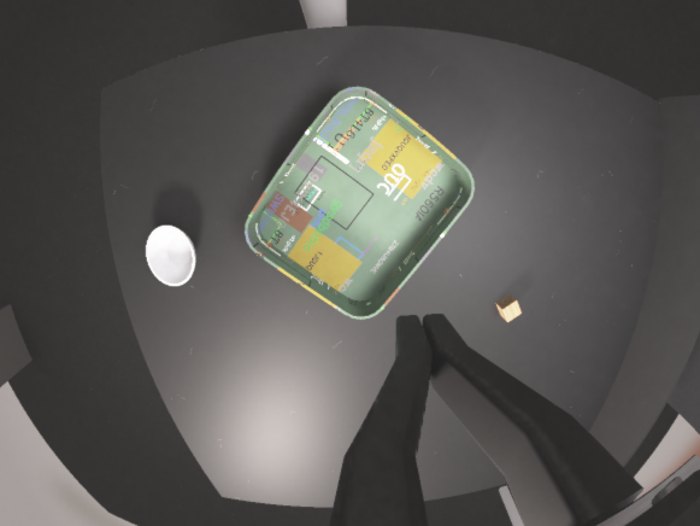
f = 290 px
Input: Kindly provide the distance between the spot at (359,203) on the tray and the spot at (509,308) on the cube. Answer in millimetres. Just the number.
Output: 253
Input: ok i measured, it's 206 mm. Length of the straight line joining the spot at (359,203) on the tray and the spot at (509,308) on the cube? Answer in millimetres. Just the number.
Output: 206
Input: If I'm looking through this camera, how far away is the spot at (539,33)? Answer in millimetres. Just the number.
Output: 704
